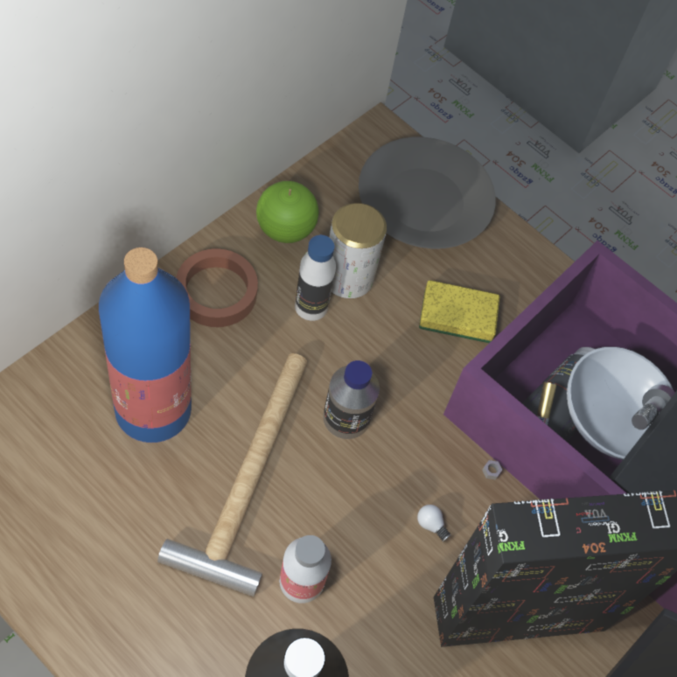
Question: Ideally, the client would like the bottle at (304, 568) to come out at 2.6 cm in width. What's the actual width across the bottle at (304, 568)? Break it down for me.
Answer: Distance ≈ 112.4 cm
Edge pixels: (283, 563), (327, 574)
Size in the image = √((327 − 283)² + (574 − 563)²) = 45 px
Focal length ≈ 1090 px
Actual size = distance × size in the image ÷ focal length = 112.4 × 45 ÷ 1090 = 4.6 cm
